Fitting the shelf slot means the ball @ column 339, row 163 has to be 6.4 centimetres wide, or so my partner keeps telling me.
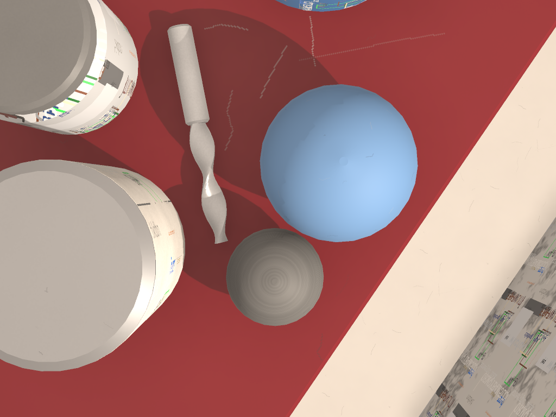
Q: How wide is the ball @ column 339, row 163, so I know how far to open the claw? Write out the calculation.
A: Distance ~ 38.1 cm
Endpoints: (261, 152), (415, 174)
Apparent span = sqrt((415 - 261)**2 + (174 - 152)**2) = 156 px
Focal length ~ 930 px
True span = distance * apparent span / focal length = 38.1 * 156 / 930 = 6.4 cm
